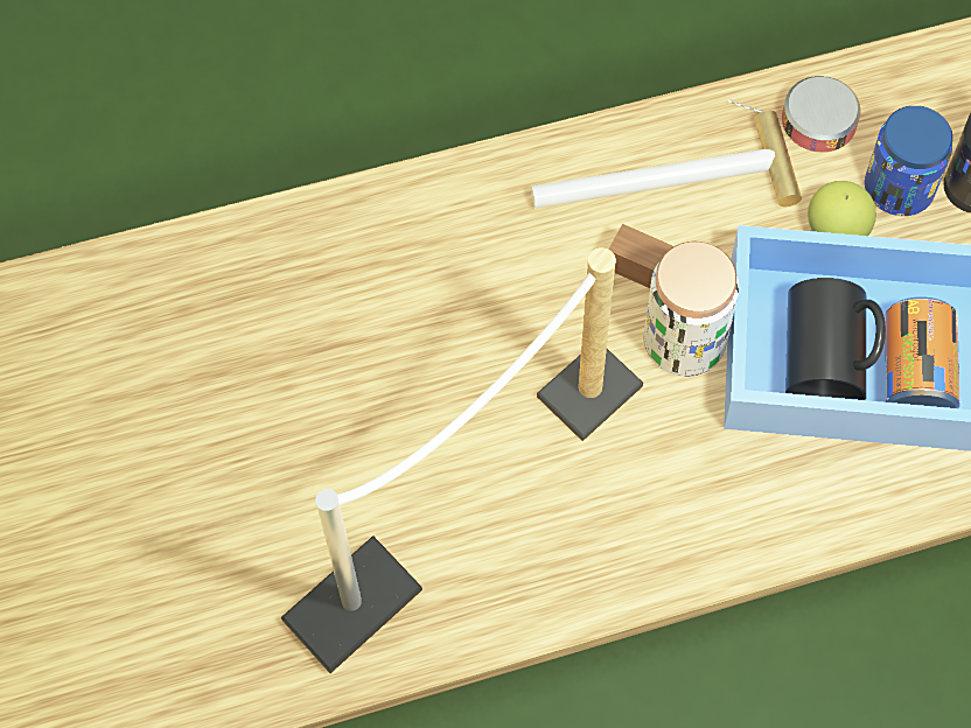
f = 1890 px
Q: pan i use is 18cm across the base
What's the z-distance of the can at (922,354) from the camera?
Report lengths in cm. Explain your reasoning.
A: True size ≈ 11.3 cm
Edges: (923, 298), (923, 405)
Apparent size = 405 - 298 = 107 px
Depth = focal length * true size / apparent size = 1890 * 11.3 / 107 = 199.6 cm
